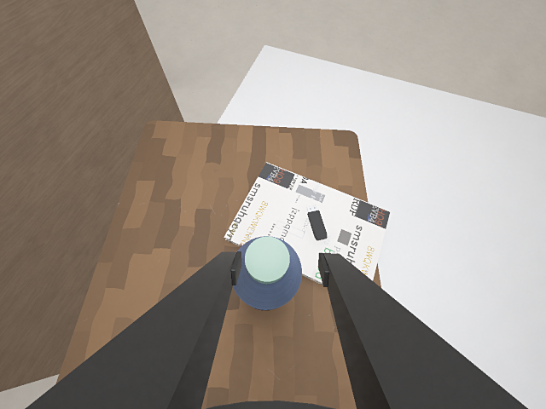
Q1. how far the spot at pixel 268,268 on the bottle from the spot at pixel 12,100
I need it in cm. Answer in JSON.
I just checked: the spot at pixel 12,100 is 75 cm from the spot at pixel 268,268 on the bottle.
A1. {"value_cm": 75}

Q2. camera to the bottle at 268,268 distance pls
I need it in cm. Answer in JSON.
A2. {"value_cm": 20.7}

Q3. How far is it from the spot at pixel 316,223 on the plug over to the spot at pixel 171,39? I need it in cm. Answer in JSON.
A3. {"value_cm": 318.7}

